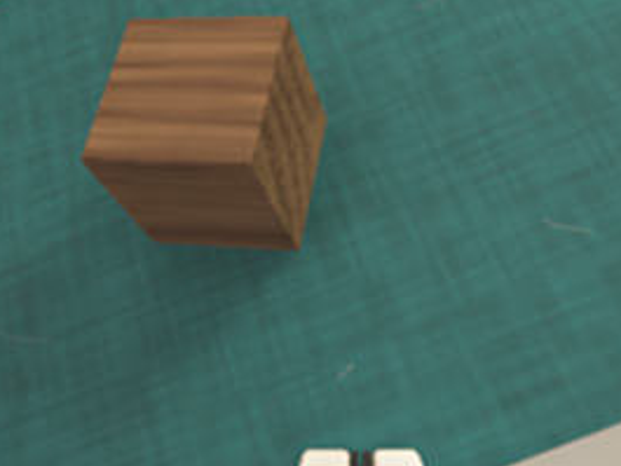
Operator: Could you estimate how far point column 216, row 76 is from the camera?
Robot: 261 mm
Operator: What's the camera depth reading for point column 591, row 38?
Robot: 302 mm
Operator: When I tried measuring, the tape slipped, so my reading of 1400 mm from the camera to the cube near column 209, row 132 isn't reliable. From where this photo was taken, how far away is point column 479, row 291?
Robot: 265 mm
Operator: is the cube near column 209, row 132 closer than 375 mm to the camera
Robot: yes
